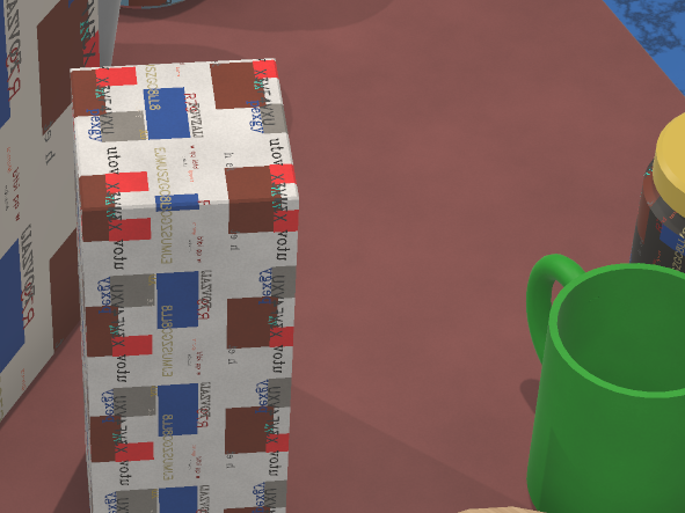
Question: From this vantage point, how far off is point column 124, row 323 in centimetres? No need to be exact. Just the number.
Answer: 85

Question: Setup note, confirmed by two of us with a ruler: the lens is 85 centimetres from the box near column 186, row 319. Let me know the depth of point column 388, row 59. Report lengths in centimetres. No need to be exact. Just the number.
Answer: 118

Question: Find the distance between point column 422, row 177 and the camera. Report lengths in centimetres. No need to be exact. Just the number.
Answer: 112

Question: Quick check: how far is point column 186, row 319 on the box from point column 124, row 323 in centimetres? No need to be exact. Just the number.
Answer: 2

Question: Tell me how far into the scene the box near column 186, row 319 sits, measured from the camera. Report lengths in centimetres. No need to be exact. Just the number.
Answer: 85

